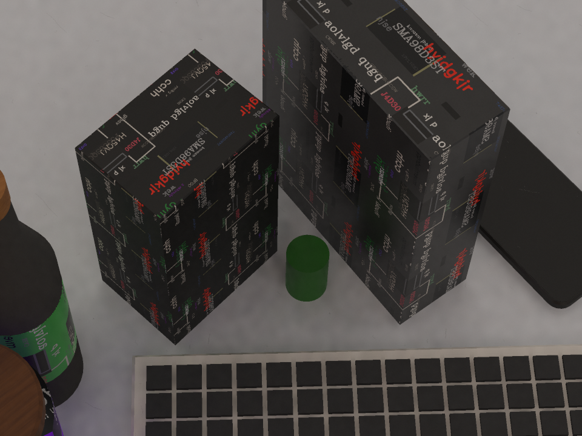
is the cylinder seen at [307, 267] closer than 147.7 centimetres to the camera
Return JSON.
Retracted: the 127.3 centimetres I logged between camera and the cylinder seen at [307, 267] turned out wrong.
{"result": true}
